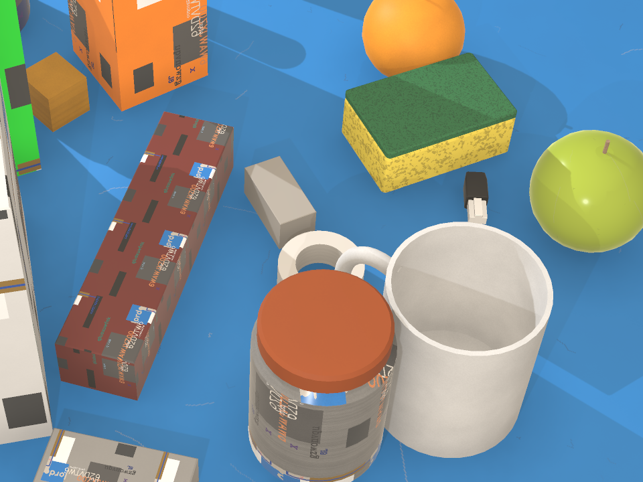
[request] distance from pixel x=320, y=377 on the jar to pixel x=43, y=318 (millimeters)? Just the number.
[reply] 226
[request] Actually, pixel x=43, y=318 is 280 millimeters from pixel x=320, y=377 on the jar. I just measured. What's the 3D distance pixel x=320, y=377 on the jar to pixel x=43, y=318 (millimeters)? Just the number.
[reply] 280
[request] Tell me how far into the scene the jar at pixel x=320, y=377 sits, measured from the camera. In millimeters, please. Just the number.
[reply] 840
